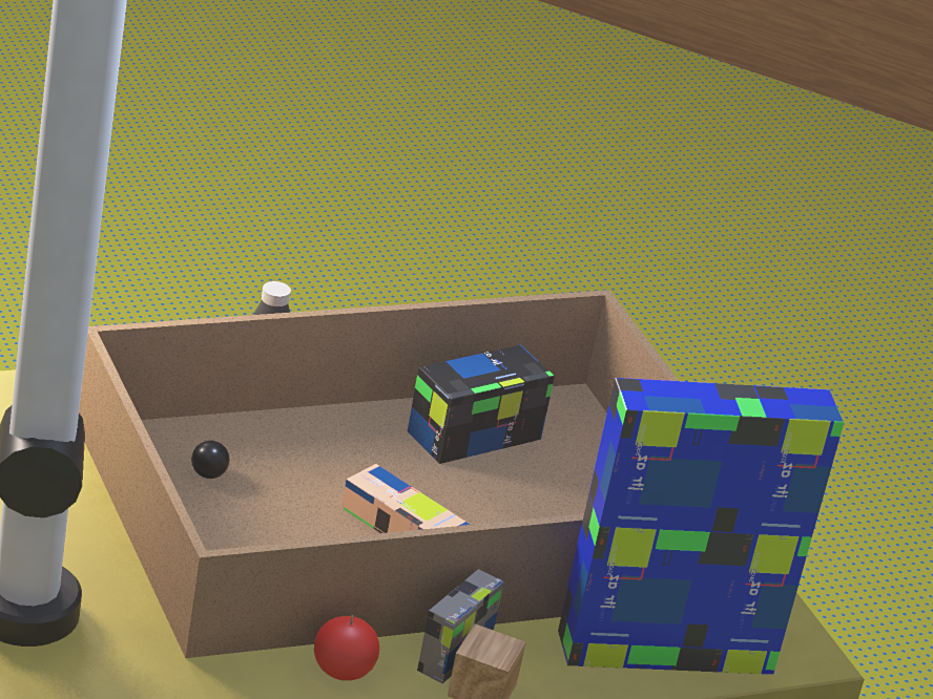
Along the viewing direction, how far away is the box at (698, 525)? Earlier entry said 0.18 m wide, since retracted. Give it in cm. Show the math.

Actual span ≈ 21.8 cm
Opposite edges: (587, 502), (807, 551)
Span in pixels = √((807 - 587)² + (551 - 502)²) = 225 px
Focal length ≈ 2920 px
Distance = focal length · actual span / span in pixels = 2920 · 21.8 / 225 = 282.9 cm
